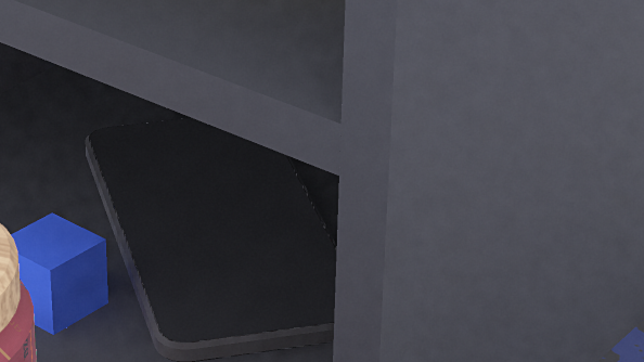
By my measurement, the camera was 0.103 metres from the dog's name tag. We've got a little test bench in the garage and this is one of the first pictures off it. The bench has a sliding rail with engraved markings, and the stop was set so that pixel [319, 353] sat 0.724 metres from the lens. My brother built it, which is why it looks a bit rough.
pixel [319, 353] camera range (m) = 0.724
